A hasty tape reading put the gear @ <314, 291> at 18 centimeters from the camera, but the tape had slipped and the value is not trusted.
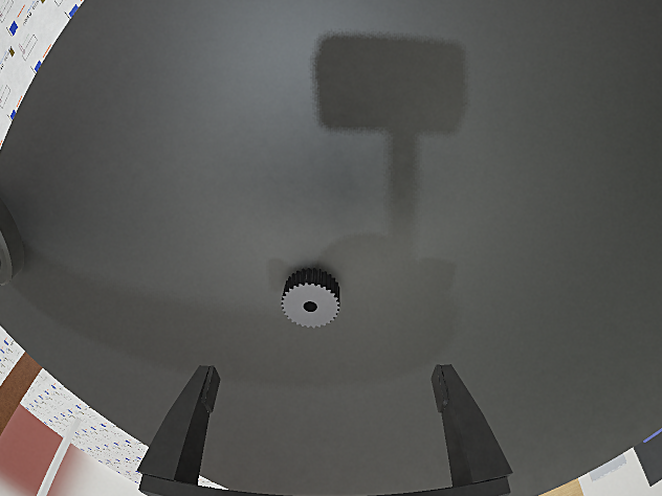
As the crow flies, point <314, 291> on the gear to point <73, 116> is 17.7 centimeters.
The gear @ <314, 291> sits 18.3 centimeters from the camera.
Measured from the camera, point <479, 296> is 20.1 centimeters away.
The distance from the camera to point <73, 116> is 14.5 centimeters.
